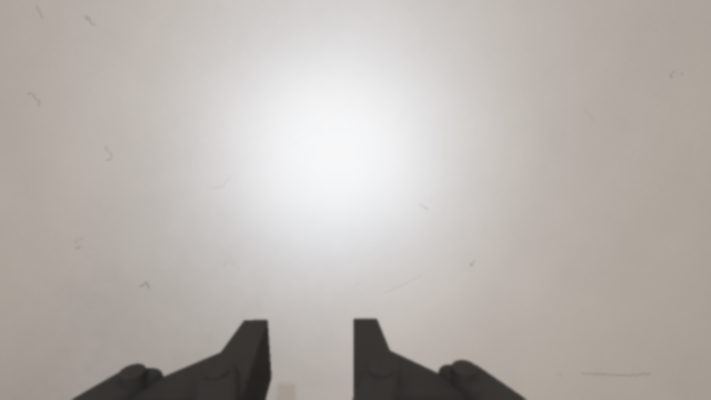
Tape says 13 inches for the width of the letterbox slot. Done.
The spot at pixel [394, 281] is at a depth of 6 inches.
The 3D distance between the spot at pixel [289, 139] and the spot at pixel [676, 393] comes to 6 inches.
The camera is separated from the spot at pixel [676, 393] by 6 inches.
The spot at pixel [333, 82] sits 5 inches from the camera.
